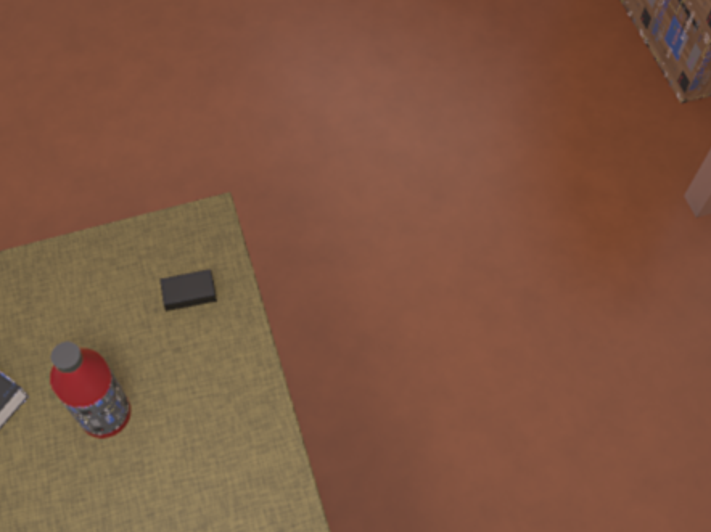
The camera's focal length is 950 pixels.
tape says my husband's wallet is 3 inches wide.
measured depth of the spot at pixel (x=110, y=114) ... 87 inches
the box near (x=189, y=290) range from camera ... 47 inches
